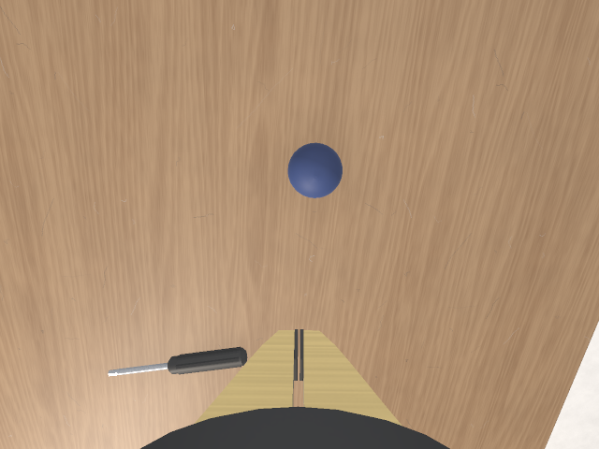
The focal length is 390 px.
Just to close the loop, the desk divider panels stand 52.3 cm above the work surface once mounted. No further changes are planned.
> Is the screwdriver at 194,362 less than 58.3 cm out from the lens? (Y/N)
Y
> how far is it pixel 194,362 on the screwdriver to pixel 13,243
about 19.9 cm
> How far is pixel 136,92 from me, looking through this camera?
about 31 cm
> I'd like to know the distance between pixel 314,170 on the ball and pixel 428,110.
about 10.6 cm
